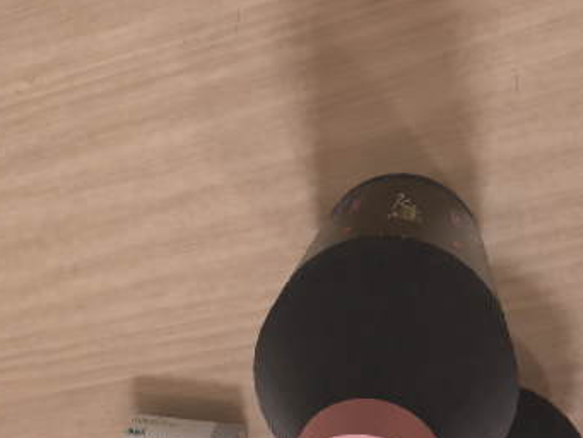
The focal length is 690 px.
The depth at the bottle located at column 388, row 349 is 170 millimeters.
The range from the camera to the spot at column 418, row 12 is 304 millimeters.
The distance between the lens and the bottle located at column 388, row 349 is 170 millimeters.
